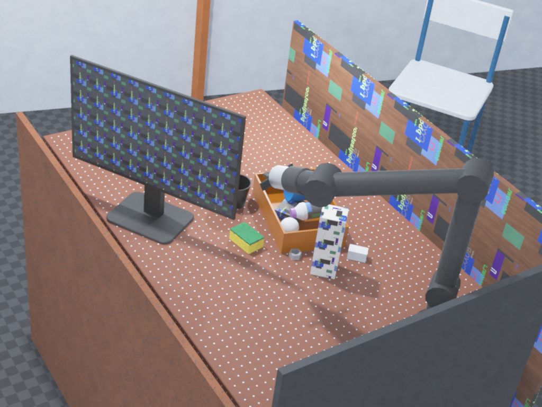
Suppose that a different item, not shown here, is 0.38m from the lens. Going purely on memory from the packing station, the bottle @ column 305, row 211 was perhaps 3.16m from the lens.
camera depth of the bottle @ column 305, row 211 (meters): 2.69
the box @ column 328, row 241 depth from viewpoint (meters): 2.49
